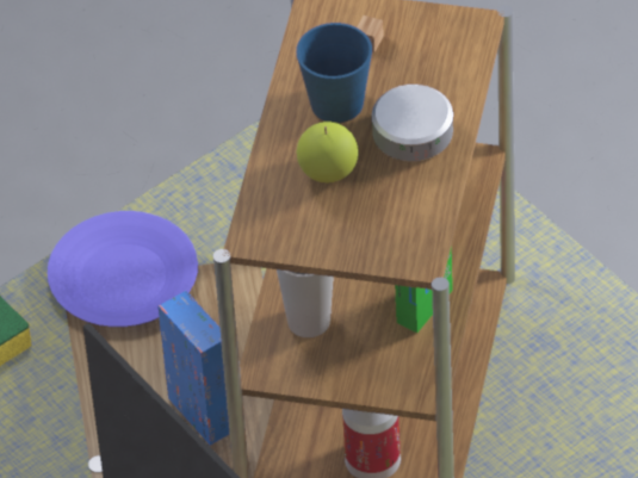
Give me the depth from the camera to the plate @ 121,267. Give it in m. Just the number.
4.9
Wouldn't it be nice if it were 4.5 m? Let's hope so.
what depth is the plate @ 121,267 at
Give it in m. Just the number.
4.9
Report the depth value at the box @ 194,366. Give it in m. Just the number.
4.7
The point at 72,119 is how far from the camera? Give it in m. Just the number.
5.9
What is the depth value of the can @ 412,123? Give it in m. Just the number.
4.4
